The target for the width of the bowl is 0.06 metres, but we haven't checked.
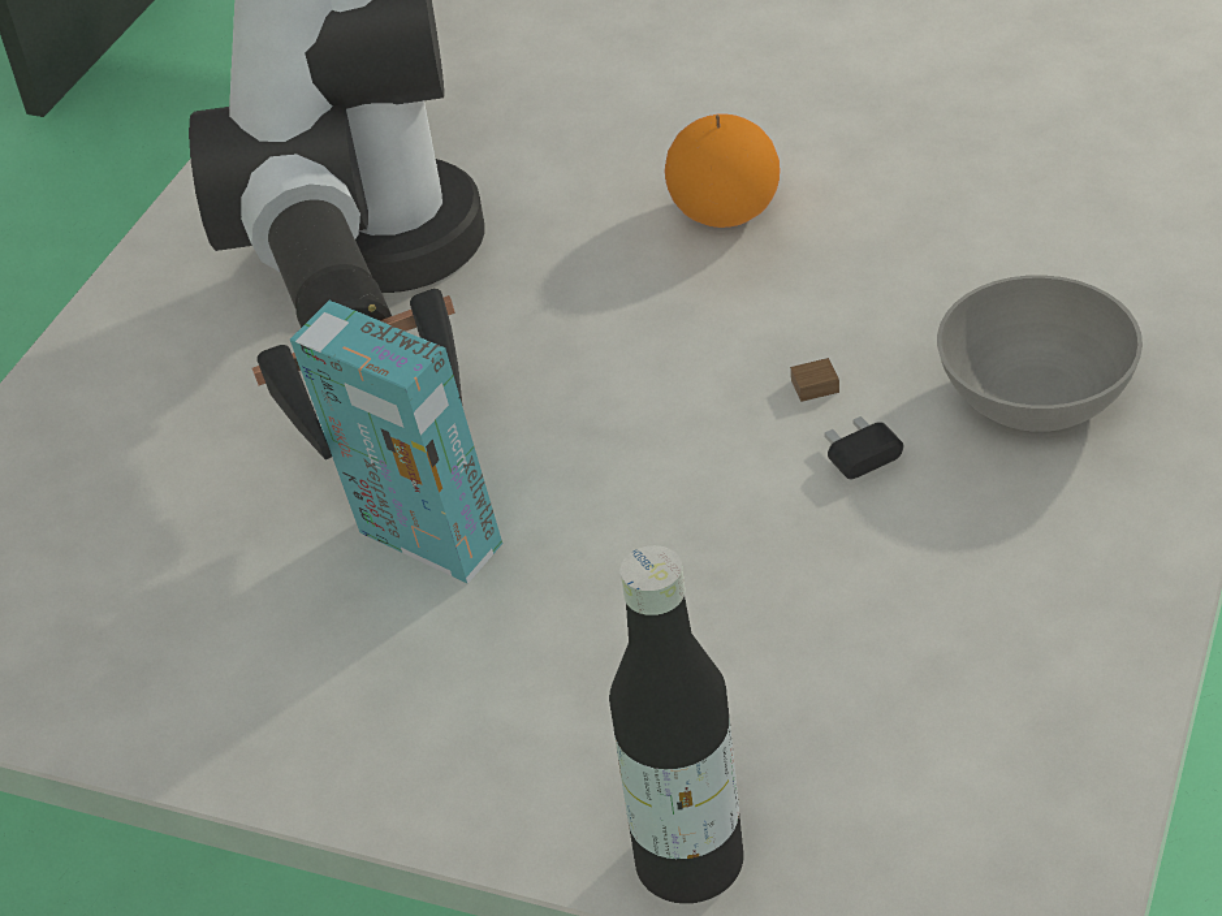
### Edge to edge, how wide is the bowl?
about 0.13 metres

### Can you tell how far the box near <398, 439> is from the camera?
about 1.32 metres

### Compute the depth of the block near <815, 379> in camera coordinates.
about 1.5 metres

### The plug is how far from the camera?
about 1.44 metres

